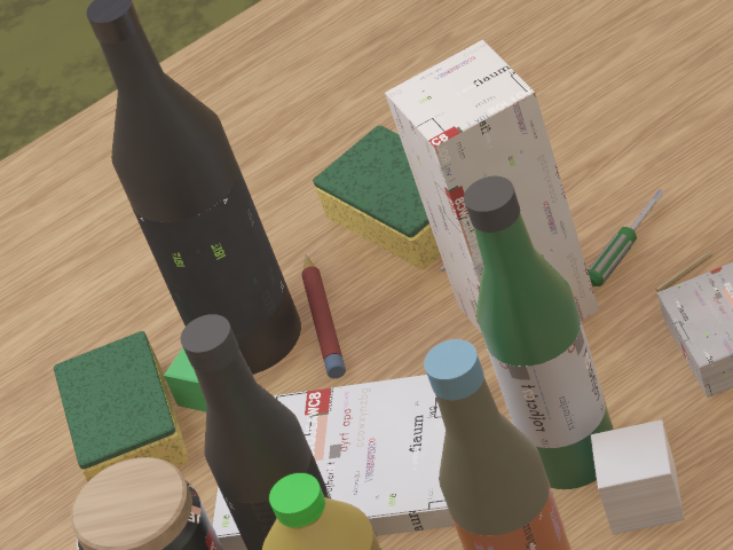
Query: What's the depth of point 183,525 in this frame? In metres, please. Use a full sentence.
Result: Measured from the camera, point 183,525 is 1.58 m away.
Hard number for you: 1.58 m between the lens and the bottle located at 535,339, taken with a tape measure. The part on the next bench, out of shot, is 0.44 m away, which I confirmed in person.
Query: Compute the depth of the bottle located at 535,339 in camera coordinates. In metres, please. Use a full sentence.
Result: The camera depth at the bottle located at 535,339 is 1.58 m.
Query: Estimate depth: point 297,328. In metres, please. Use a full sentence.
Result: The range from the camera to point 297,328 is 1.84 m.
